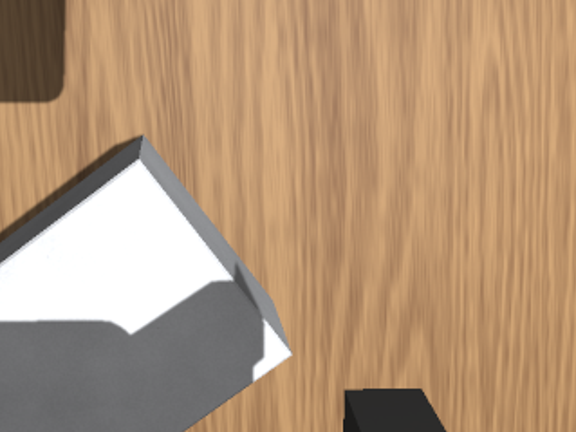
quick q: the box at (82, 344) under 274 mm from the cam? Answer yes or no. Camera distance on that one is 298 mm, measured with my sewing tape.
No.
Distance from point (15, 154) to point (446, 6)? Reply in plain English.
It comes to 190 mm.
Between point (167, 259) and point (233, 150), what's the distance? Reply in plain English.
I get 72 mm.
